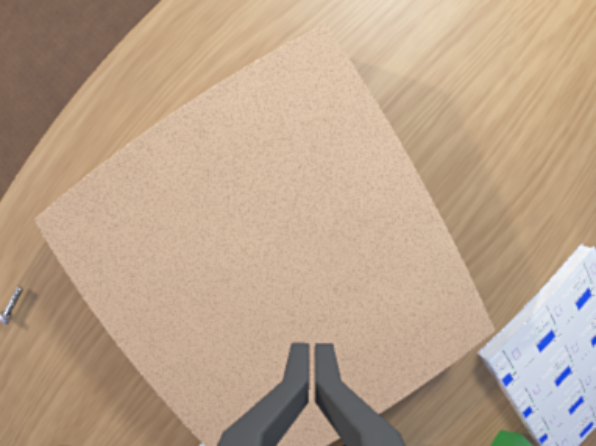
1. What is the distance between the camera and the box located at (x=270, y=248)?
23.8 cm
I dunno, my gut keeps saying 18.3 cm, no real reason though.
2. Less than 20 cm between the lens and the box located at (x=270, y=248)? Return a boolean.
false
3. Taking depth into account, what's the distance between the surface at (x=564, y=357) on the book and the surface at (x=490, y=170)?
20.7 cm
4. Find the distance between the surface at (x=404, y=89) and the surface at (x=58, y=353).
35.4 cm
